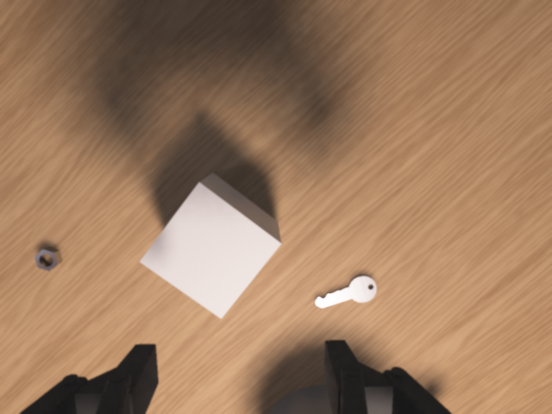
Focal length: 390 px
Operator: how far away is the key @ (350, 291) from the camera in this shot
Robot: About 25.9 cm.
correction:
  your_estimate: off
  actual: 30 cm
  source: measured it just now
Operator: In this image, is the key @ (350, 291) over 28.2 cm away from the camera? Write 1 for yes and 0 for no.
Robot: 1
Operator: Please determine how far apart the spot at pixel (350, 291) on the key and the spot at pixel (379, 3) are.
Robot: About 20.8 cm.
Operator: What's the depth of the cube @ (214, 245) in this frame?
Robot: About 23.3 cm.
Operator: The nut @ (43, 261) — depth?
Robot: About 29 cm.
